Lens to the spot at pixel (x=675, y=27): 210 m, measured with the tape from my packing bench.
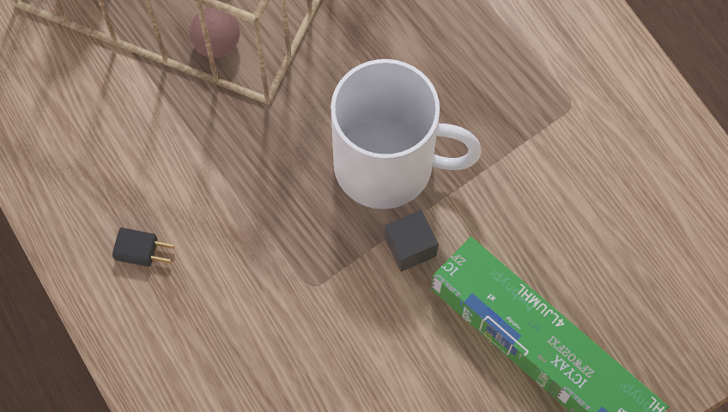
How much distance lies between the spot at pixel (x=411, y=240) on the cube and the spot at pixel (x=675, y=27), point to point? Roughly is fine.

~122 cm

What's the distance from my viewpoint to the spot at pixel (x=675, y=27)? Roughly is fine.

Roughly 213 cm. The 210 m figure must have the wrong number or unit.

